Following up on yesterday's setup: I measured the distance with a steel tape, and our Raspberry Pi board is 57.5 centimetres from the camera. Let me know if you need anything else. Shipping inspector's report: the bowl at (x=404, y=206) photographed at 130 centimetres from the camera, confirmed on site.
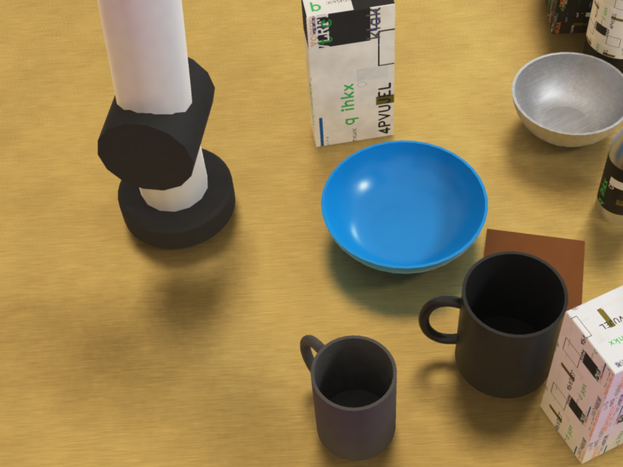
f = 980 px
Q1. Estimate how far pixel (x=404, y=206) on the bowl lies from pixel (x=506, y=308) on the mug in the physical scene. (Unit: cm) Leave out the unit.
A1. 21

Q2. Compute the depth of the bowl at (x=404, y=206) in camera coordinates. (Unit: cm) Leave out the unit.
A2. 130

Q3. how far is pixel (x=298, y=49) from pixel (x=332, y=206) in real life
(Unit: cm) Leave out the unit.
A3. 34.8

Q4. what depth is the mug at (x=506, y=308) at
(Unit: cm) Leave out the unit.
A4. 117.1

